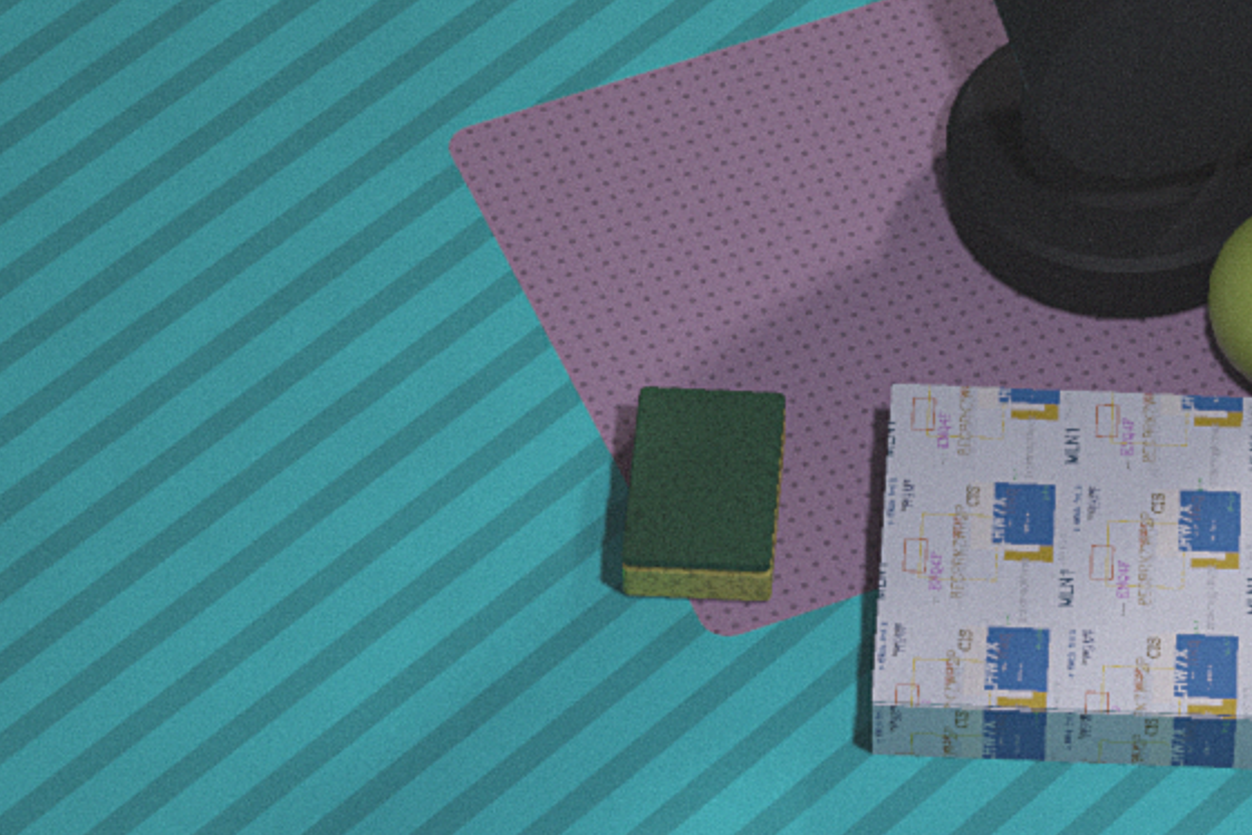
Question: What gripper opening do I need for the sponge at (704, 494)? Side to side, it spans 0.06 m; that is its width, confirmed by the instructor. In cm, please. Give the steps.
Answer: True size ≈ 6.0 cm, as given
Answer: 6.0 cm
